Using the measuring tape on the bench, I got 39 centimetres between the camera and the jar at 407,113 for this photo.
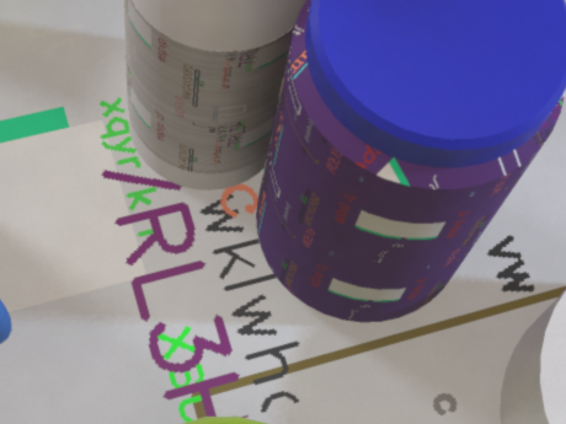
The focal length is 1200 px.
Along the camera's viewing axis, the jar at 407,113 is 39 centimetres out.
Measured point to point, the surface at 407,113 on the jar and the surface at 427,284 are 14 centimetres apart.
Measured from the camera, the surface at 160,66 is 48 centimetres away.
